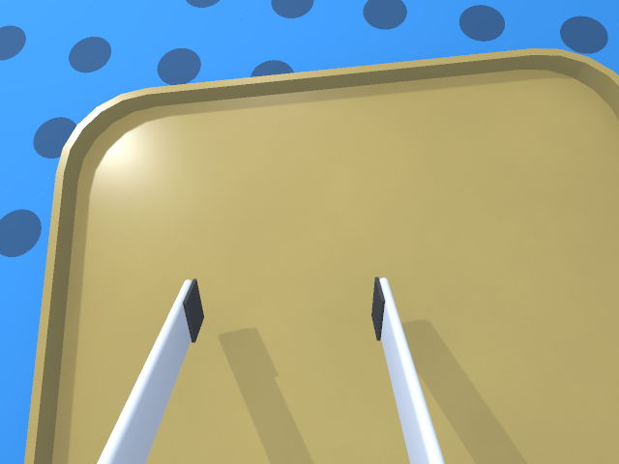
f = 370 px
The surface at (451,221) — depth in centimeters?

17.2 cm

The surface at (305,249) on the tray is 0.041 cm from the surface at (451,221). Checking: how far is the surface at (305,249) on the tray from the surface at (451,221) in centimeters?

About 7 cm, going by the photo. Is 0.041 cm a typo?

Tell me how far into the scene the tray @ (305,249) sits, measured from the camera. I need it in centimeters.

17.2 cm

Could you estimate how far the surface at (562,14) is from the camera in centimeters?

20.4 cm

